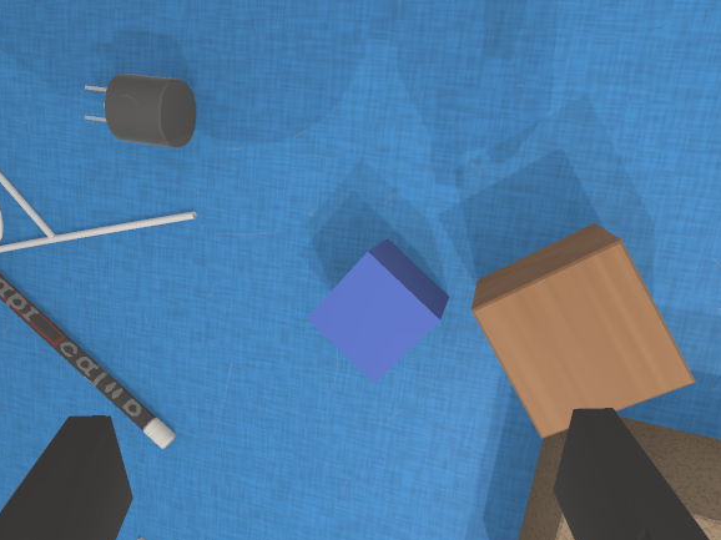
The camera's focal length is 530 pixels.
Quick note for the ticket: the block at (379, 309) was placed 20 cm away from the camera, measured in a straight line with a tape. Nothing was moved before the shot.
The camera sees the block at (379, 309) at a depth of 20 cm.
